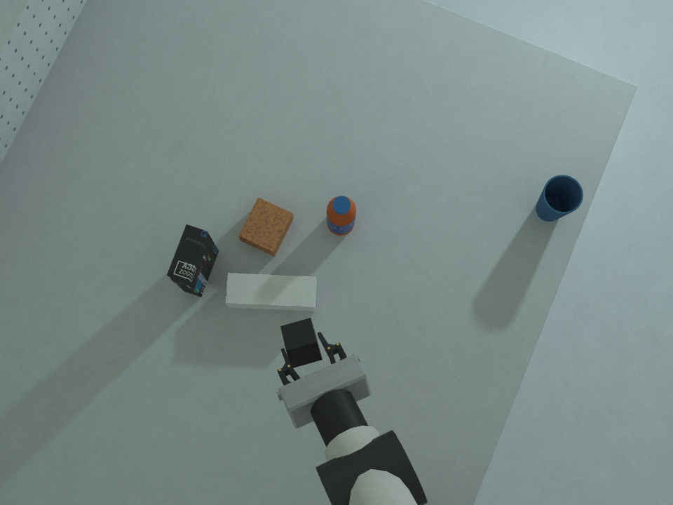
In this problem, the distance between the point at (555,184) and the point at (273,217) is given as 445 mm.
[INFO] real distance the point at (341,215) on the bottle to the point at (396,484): 471 mm
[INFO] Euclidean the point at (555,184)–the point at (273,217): 445 mm
